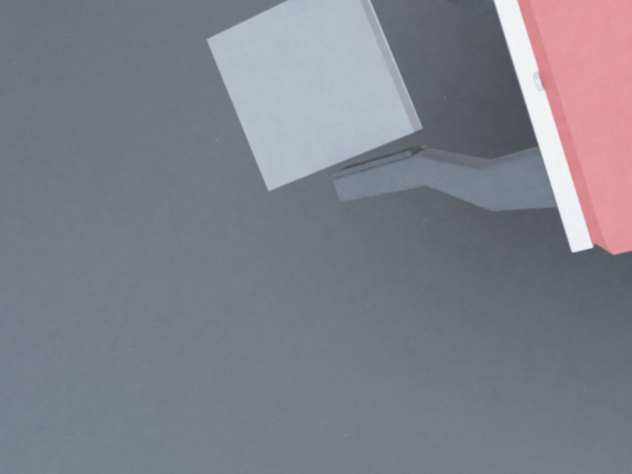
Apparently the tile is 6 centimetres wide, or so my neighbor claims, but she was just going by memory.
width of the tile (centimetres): 4.7
